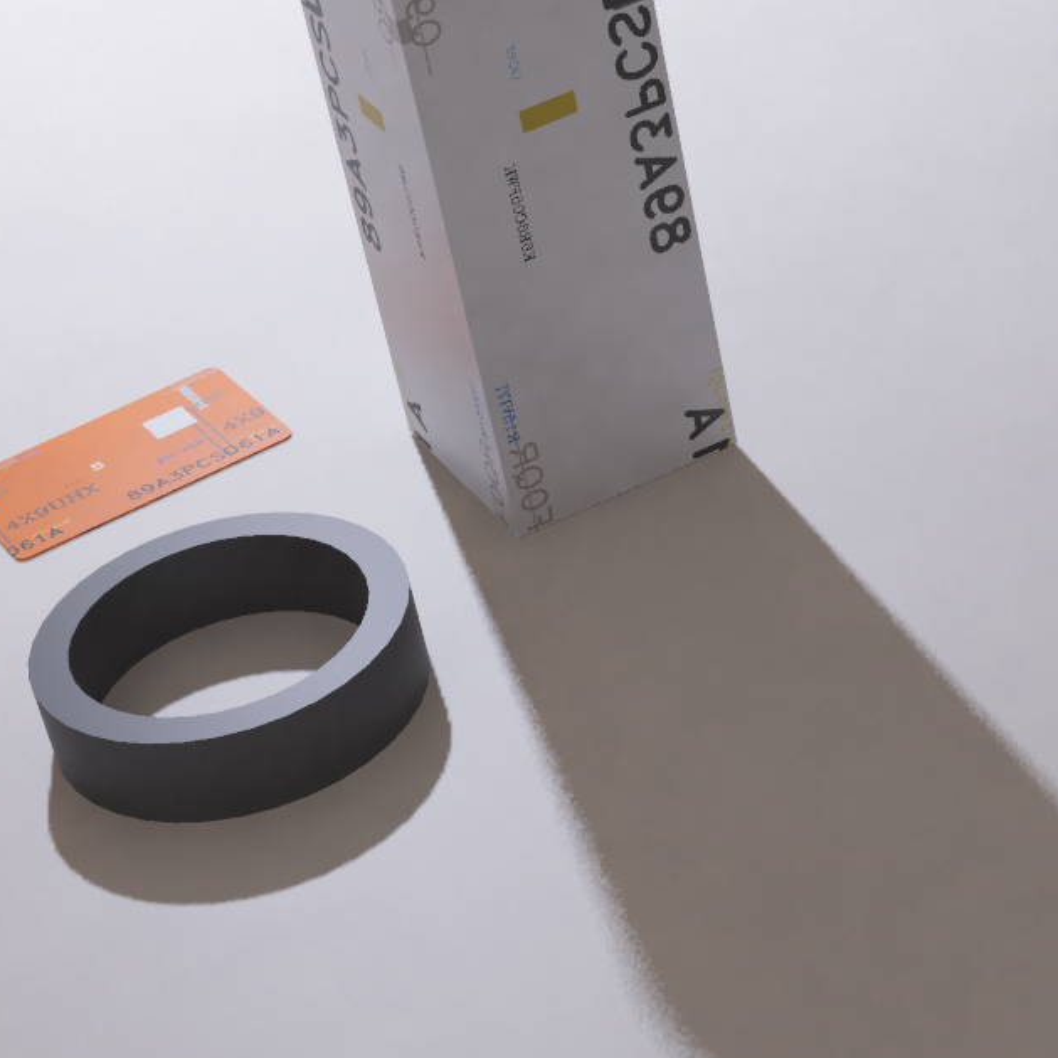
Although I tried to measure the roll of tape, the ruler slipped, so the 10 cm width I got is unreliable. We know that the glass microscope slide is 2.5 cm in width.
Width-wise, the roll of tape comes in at 9 cm.
